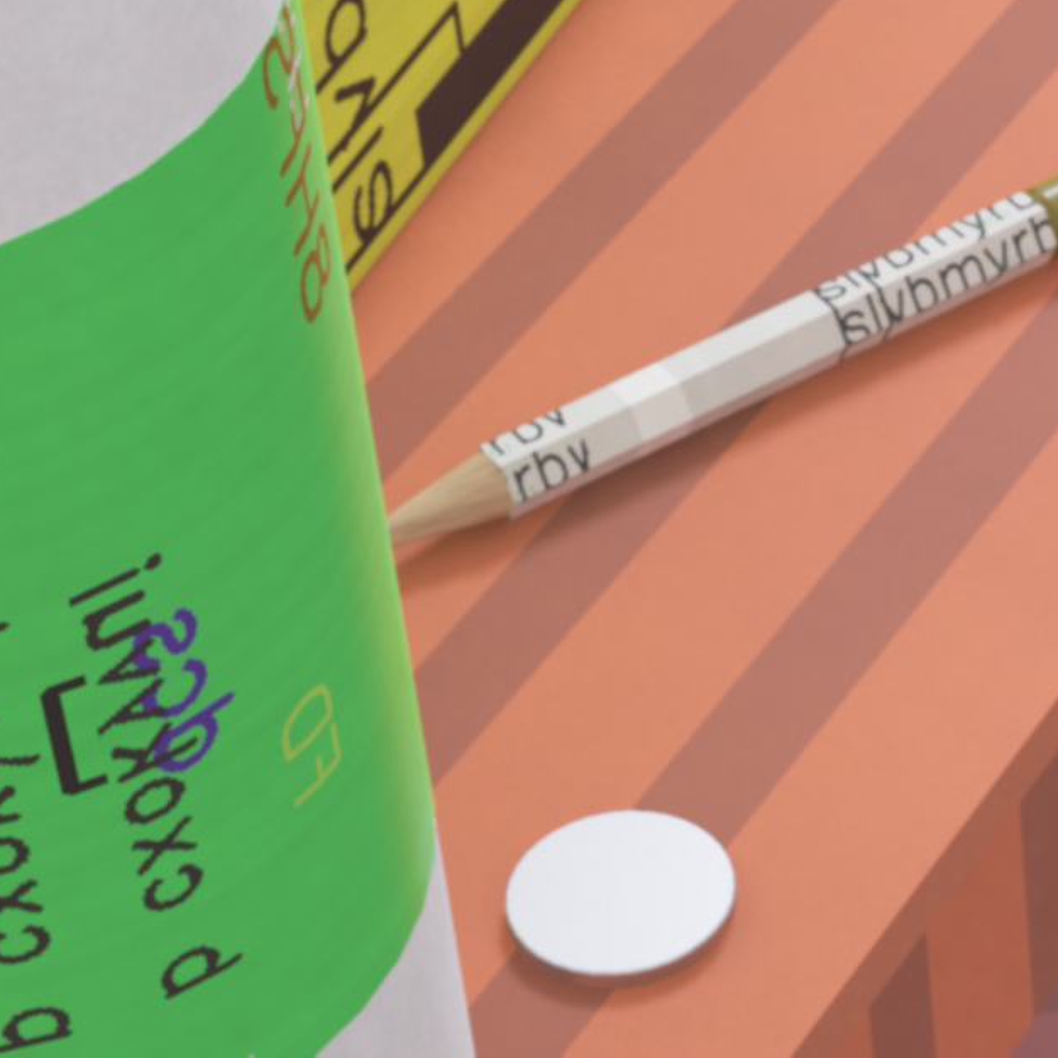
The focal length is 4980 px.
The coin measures 1.9 centimeters across.
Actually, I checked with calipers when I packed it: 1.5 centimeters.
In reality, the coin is 1.5 centimeters wide.
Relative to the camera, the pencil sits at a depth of 36.4 centimeters.
